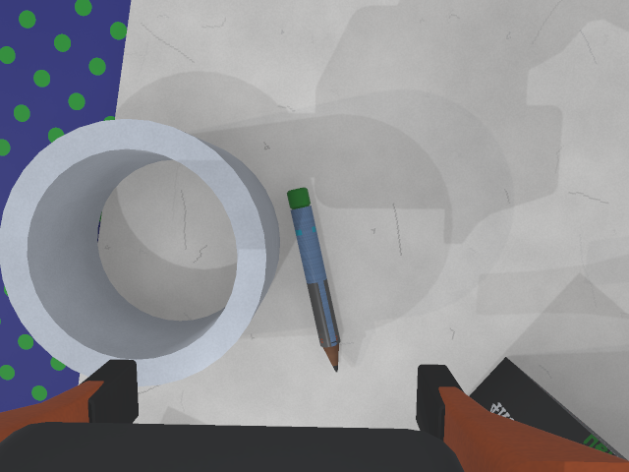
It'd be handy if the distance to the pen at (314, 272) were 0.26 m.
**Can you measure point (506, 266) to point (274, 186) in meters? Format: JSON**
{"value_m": 0.114}

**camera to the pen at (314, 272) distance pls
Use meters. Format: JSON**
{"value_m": 0.191}

